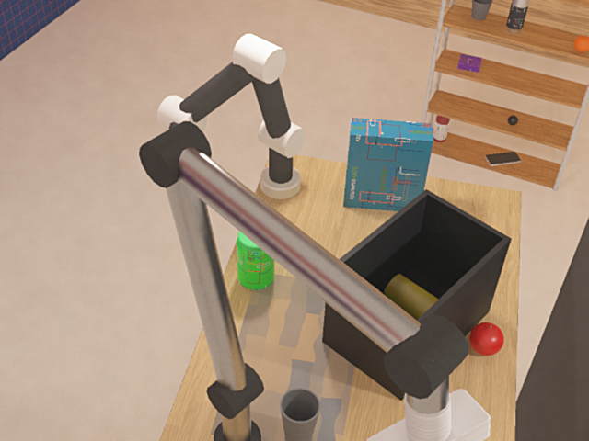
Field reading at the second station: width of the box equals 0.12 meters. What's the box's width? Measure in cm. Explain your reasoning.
Real span = 12.0 cm (your figure)
No estimate is needed, so the answer is 12.0 cm.
